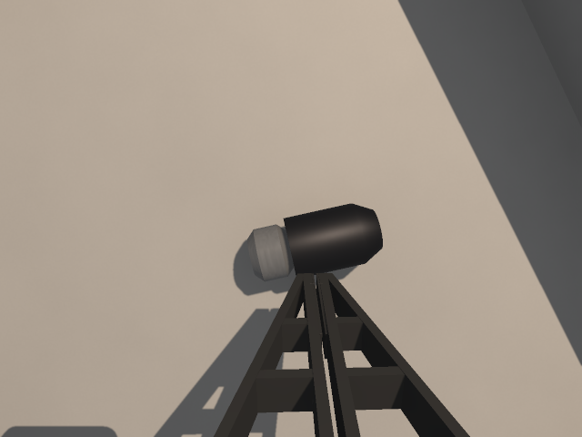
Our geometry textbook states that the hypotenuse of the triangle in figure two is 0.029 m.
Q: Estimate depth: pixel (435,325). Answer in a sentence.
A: Along the camera's viewing axis, pixel (435,325) is 0.182 m out.
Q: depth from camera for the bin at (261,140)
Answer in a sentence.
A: The range from the camera to the bin at (261,140) is 0.172 m.
